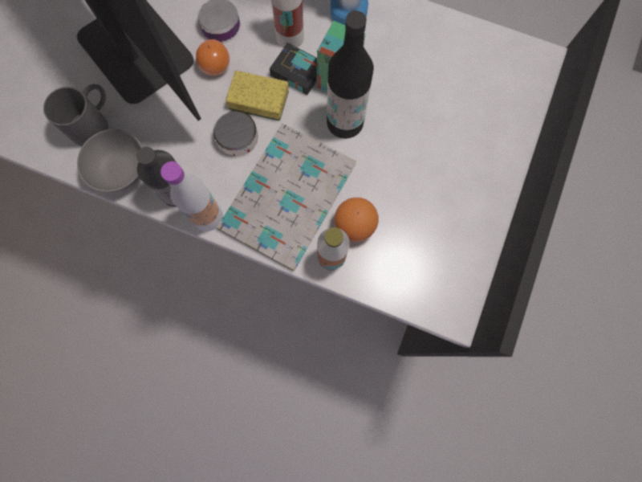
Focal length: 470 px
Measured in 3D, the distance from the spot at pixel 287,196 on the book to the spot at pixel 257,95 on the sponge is 0.214 meters.
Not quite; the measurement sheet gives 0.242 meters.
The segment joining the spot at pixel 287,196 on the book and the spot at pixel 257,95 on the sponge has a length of 0.242 meters.
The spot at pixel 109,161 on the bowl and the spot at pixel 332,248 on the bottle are 0.566 meters apart.
